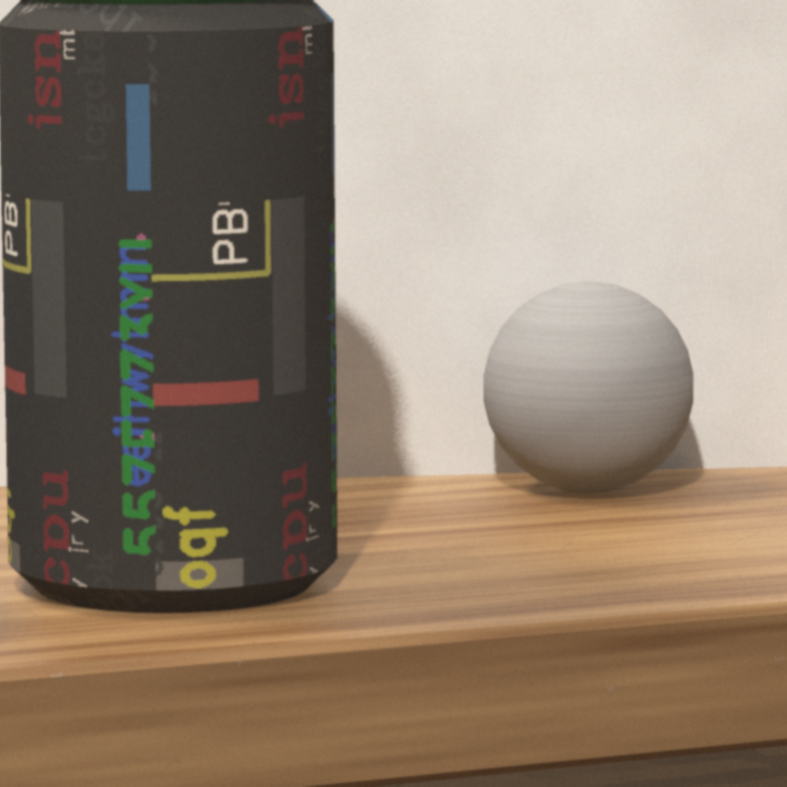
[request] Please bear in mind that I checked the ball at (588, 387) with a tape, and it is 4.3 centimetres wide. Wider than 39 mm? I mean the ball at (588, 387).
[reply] Yes.
